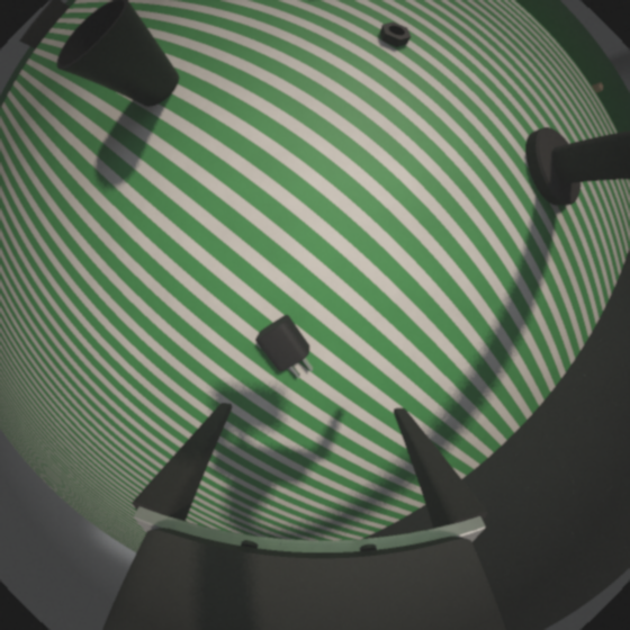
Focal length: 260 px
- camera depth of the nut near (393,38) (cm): 13
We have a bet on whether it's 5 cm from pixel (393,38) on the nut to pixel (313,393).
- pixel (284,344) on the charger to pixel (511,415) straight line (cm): 31
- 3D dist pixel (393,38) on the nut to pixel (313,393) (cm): 35
